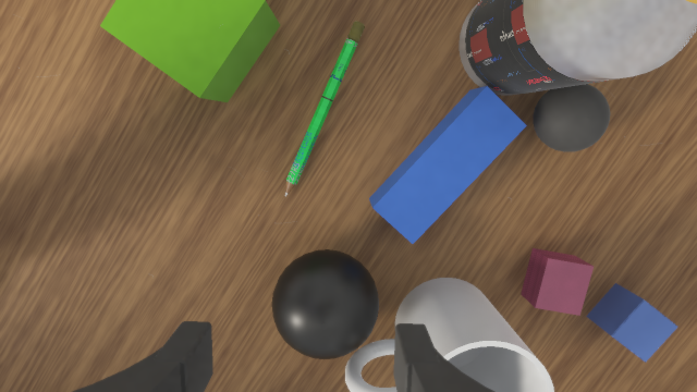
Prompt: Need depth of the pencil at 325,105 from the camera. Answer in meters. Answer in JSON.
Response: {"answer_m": 0.291}

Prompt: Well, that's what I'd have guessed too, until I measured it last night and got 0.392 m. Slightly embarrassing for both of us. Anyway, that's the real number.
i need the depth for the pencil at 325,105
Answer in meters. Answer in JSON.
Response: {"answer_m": 0.392}

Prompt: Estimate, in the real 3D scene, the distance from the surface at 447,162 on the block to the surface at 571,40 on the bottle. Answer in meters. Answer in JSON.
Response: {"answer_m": 0.148}

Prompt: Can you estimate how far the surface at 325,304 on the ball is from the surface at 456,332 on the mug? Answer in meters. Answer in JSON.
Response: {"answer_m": 0.098}

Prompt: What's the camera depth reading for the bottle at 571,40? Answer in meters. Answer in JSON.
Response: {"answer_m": 0.232}

